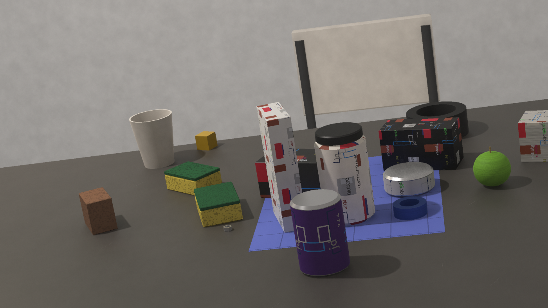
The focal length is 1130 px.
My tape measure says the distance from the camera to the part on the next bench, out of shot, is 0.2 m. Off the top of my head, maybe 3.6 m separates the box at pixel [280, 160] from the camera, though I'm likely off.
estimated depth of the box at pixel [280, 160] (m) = 1.8
